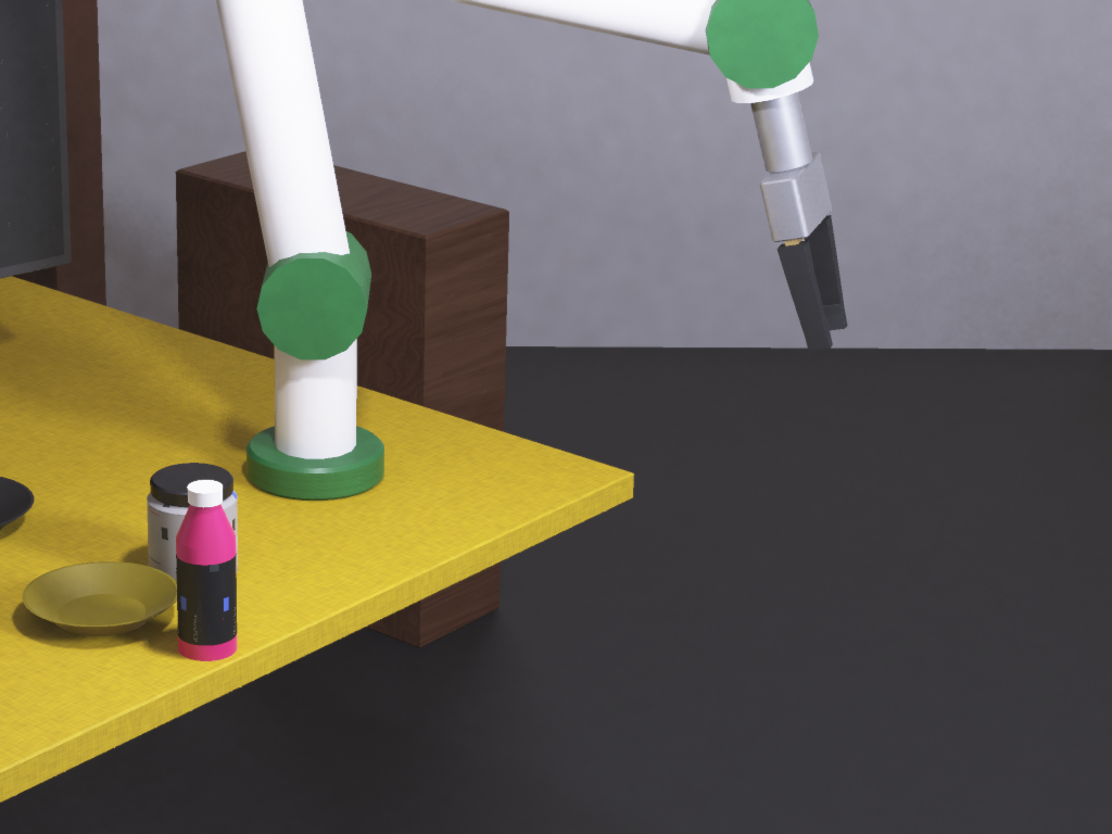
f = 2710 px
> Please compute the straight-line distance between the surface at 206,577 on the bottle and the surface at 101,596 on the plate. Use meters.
0.18
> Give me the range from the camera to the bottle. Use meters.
2.33
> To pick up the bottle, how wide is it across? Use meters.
0.05
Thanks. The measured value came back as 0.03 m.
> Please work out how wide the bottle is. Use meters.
0.03
